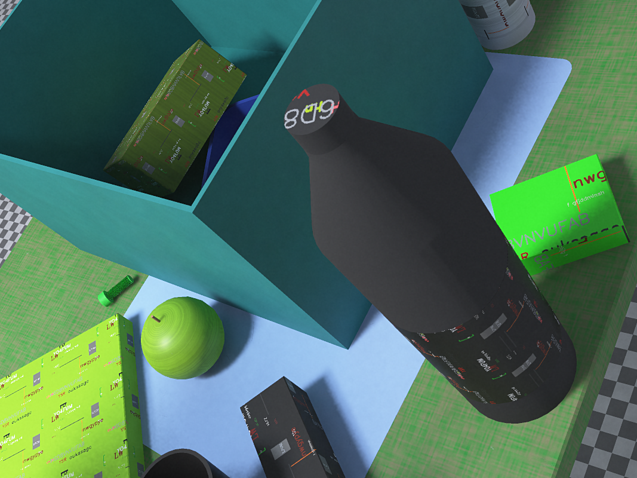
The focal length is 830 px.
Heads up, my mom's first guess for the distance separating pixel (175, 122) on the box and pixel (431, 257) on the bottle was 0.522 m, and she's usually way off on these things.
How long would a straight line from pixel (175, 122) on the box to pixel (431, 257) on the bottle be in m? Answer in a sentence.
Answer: Going straight from pixel (175, 122) on the box to pixel (431, 257) on the bottle covers 0.484 m.
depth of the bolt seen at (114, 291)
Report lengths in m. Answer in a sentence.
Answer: In camera coordinates, the bolt seen at (114, 291) has a depth of 0.87 m.
